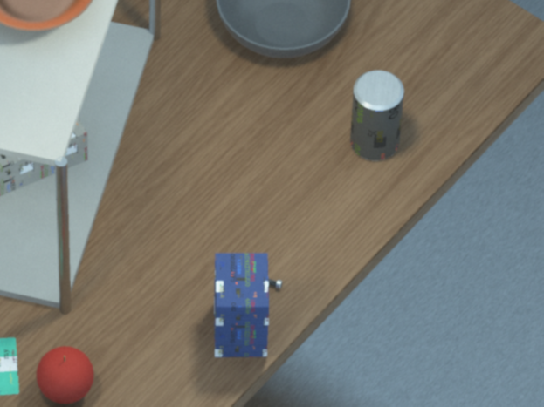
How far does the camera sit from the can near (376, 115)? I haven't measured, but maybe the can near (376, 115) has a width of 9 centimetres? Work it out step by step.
Real size: about 6.4 cm
Edge pixels: (352, 113), (401, 116)
Size in the image = sqrt((401 - 352)^2 + (116 - 113)^2) = 49 px
Focal length: about 4030 px
Depth = focal length * real size / size in the image = 4030 * 6.4 / 49 = 526.4 cm
